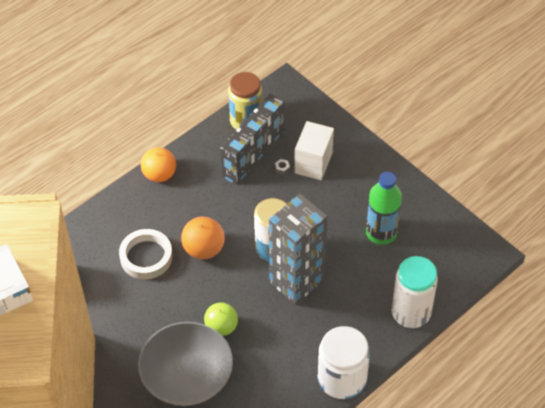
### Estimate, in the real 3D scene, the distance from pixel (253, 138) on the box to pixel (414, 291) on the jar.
1.5 ft

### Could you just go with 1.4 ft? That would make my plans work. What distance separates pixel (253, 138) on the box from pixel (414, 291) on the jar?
1.5 ft

